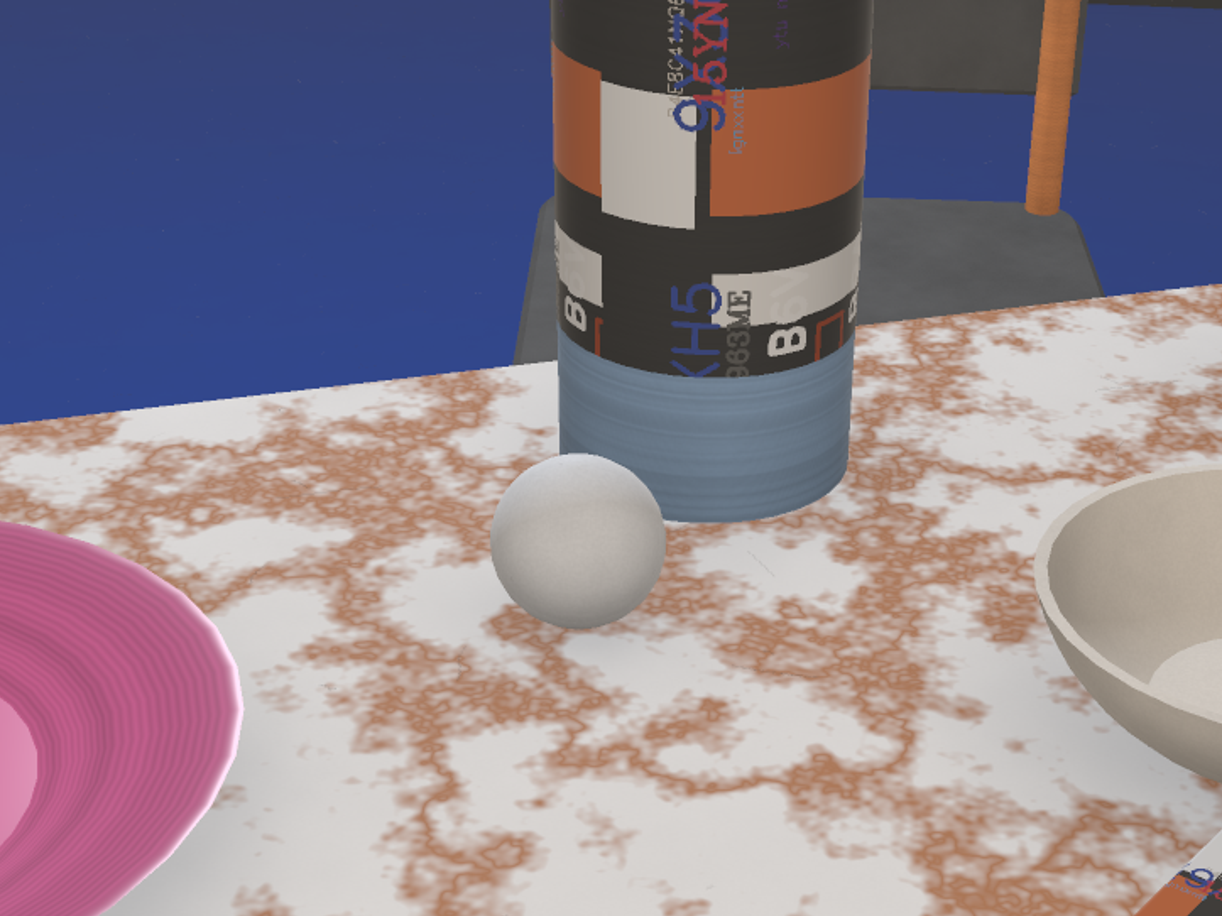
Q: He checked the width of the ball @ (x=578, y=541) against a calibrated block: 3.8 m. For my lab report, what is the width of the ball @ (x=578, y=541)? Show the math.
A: 3.8 m can't be right, so I'll go by the picture.
Depth ≈ 51.6 cm
Edges: (490, 540), (665, 540)
Size in pixels = 665 − 490 = 175 px
Focal length ≈ 2320 px
Physical size = depth × size in pixels / focal length = 51.6 × 175 / 2320 = 3.9 cm
